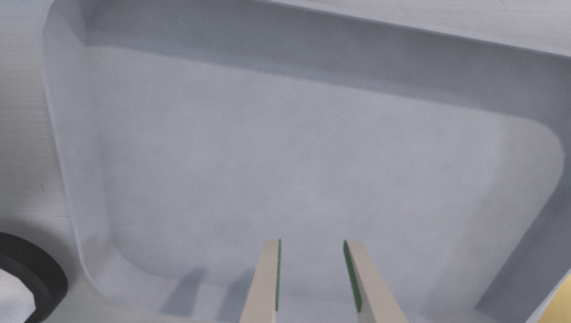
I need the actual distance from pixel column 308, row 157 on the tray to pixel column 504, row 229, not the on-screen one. ~14.9 centimetres
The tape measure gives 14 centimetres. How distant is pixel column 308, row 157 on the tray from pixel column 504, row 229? 14 centimetres
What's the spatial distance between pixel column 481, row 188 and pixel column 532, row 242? ~6.1 centimetres
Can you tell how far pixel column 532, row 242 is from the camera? ~19.1 centimetres
